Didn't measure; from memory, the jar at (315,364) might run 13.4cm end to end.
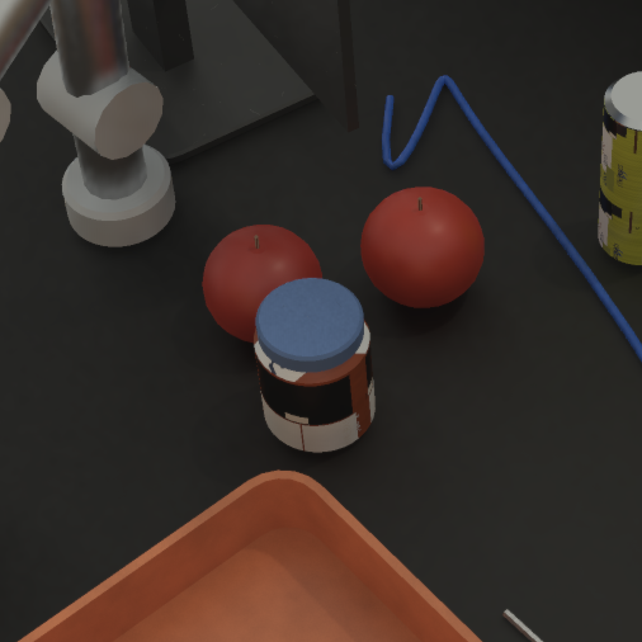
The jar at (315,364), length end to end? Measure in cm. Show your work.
Distance ~ 122.4 cm
Opposite edges: (306, 278), (321, 451)
Span in pixels = sqrt((321 - 306)**2 + (451 - 278)**2) = 174 px
Focal length ~ 1990 px
True span = distance * span in pixels / focal length = 122.4 * 174 / 1990 = 10.7 cm
